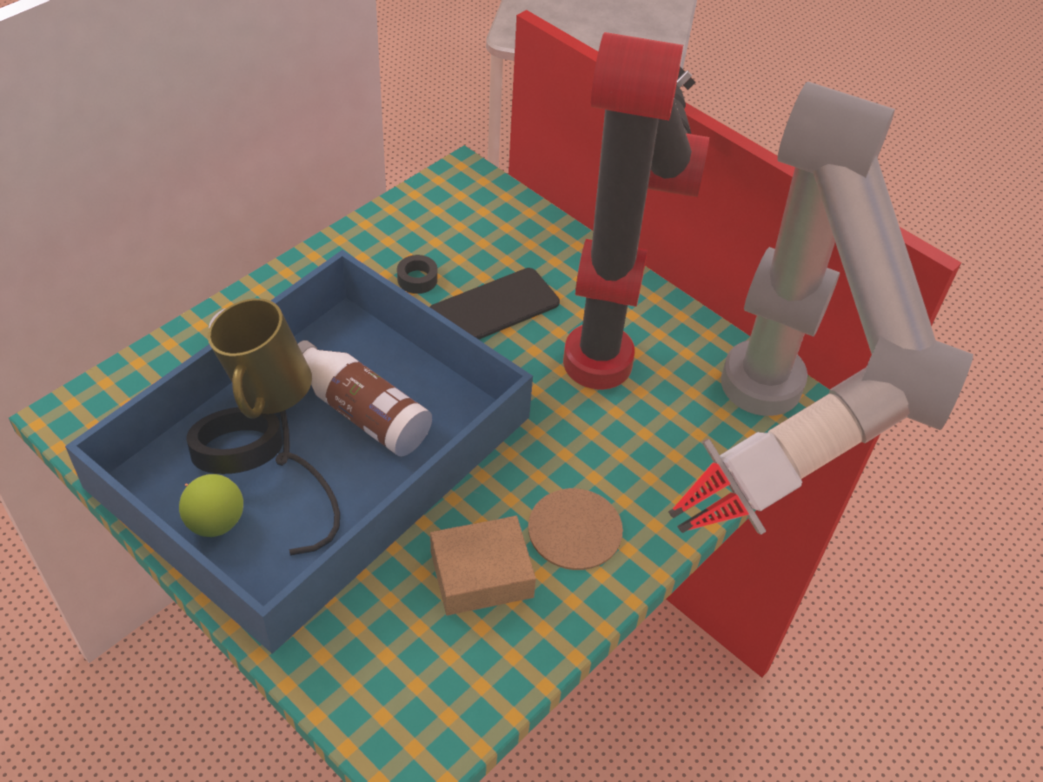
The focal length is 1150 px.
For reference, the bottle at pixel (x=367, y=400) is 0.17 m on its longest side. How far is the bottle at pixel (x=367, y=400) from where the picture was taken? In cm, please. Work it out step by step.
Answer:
Physical span = 17.0 cm (from the question)
Edges: (302, 354), (422, 440)
Apparent span = sqrt((422 - 302)**2 + (440 - 354)**2) = 148 px
Depth = focal length * physical span / apparent span = 1150 * 17.0 / 148 = 132.1 cm
